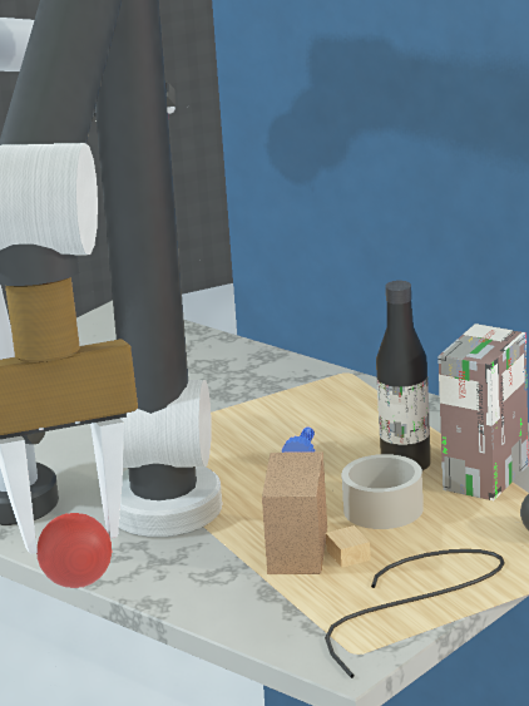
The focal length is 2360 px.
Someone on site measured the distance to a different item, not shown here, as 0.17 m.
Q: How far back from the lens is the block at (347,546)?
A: 2.6 m
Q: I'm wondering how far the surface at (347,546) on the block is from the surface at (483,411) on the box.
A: 0.23 m
